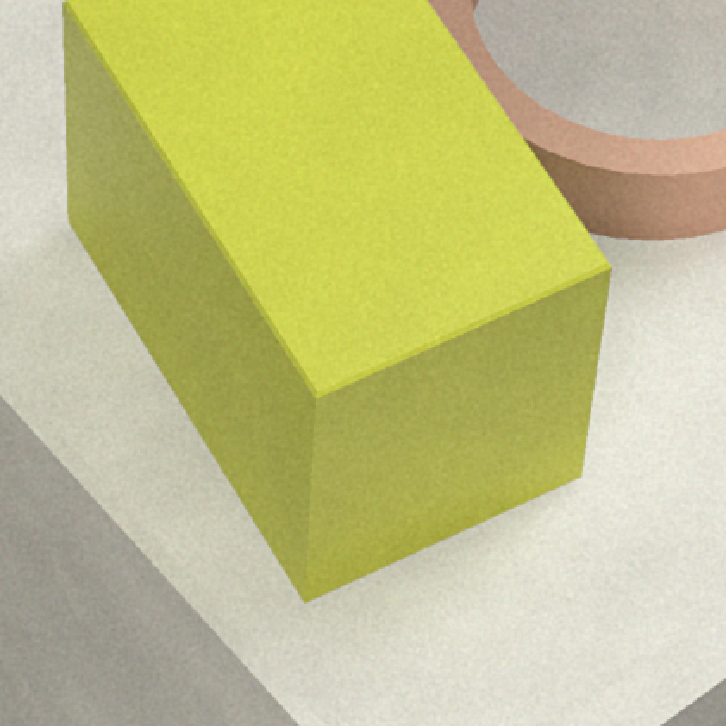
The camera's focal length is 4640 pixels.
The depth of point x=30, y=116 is 39.1 inches.
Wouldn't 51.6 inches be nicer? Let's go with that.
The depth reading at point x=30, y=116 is 39.1 inches.
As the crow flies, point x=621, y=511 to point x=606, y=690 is 1.7 inches.
